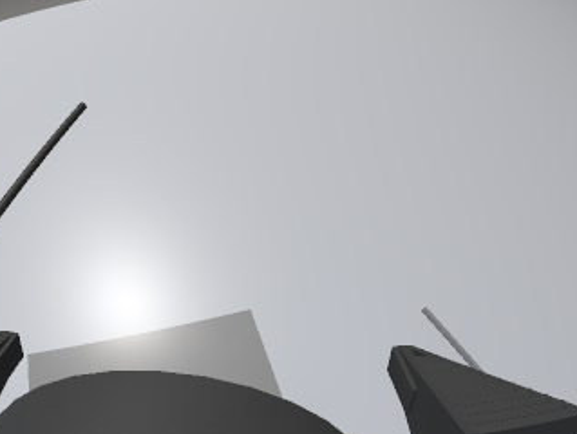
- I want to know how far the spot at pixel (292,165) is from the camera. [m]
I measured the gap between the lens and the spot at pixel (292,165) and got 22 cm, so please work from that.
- 0.22 m.
